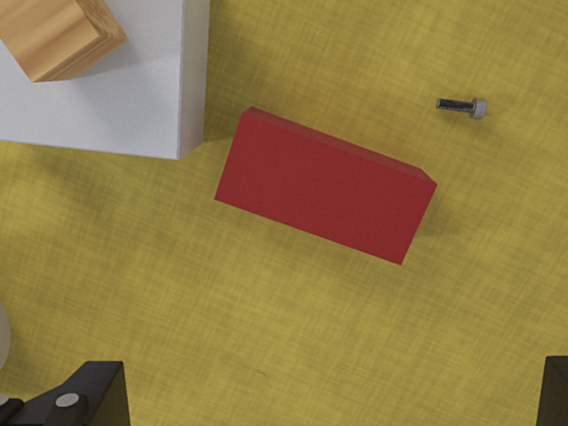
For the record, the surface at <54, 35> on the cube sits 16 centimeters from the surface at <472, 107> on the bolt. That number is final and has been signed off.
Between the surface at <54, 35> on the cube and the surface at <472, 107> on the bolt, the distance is 16 centimeters.
